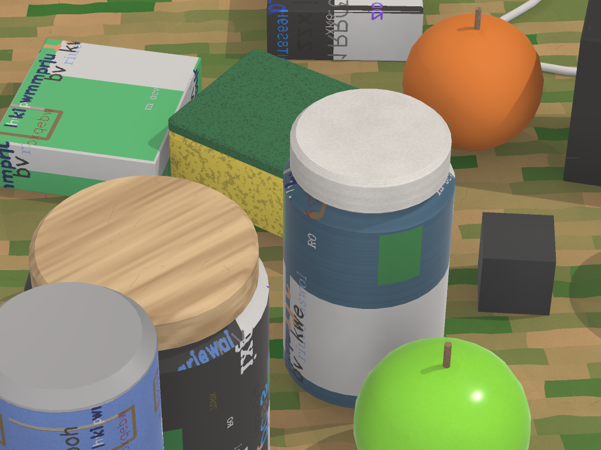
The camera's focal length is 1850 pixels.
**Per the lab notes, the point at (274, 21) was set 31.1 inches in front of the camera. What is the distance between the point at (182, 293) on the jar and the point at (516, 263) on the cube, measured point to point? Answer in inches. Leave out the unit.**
6.8

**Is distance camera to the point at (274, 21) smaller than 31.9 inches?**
Yes.

